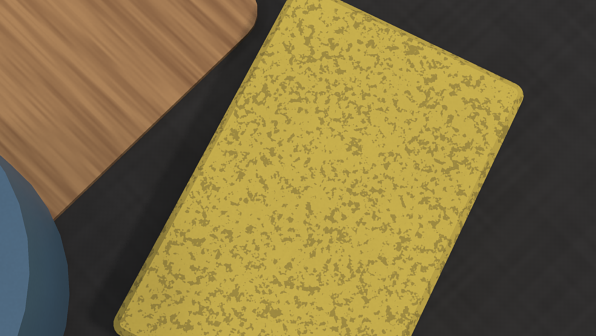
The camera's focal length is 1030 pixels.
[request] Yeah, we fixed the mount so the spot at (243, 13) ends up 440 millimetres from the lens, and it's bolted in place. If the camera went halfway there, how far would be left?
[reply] 220 millimetres
